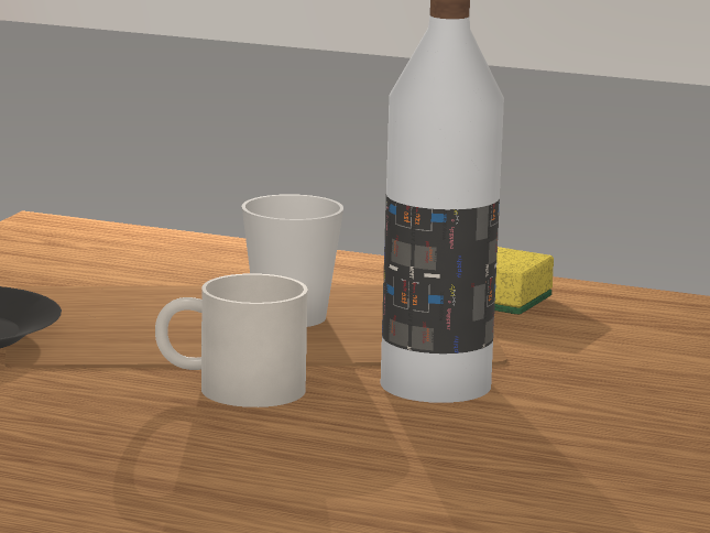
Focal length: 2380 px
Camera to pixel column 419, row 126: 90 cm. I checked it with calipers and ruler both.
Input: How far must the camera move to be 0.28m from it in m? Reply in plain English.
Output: Going by the figure you gave, it's 0.62m.
